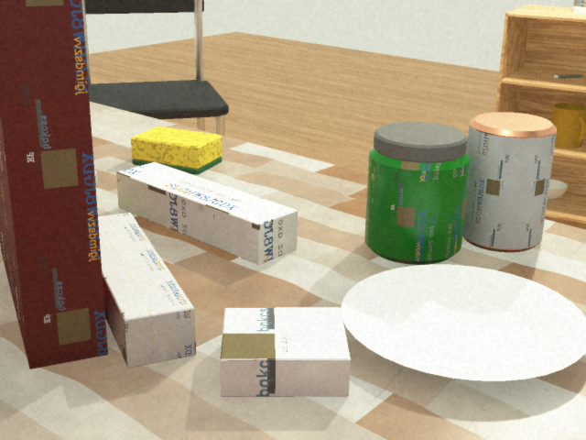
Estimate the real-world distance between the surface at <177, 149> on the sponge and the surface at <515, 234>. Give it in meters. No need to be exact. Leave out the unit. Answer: 0.39
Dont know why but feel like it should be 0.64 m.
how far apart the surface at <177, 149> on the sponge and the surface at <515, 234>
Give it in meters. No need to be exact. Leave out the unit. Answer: 0.39
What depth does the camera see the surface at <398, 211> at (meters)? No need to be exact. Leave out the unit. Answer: 0.69
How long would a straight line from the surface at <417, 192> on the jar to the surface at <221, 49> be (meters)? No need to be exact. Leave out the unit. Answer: 5.65
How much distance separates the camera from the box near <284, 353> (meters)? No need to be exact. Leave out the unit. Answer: 0.51
